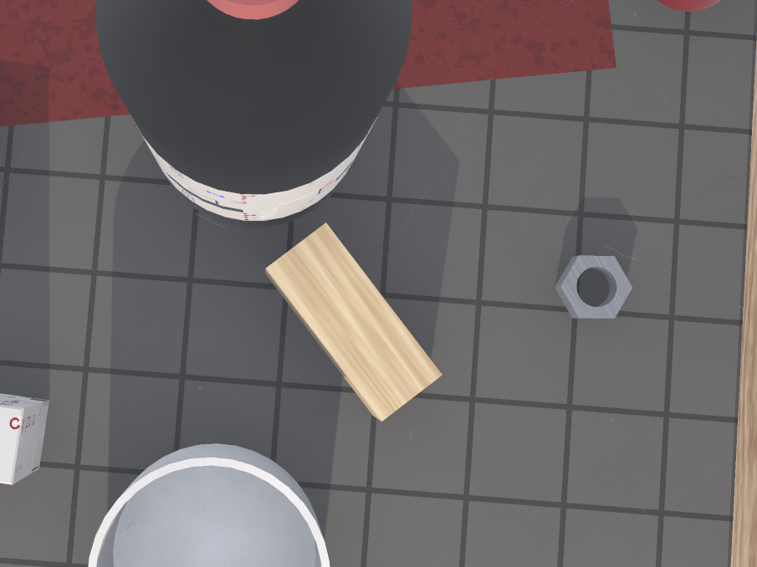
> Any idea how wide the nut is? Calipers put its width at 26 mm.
26 mm.
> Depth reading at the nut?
540 mm.
